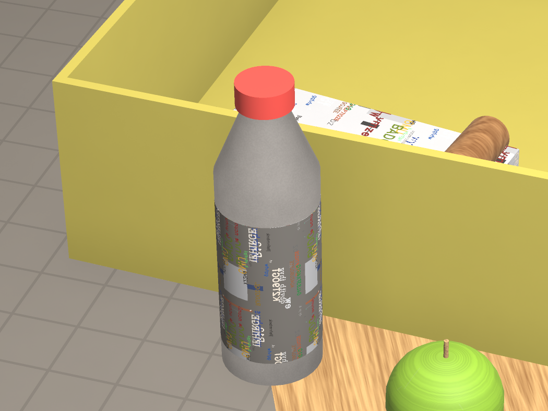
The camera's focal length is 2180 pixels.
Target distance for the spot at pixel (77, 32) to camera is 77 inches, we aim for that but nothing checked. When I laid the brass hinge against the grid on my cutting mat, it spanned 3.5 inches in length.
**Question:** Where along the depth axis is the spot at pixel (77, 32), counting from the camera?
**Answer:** Along the camera's viewing axis, the spot at pixel (77, 32) is 57.5 inches out.

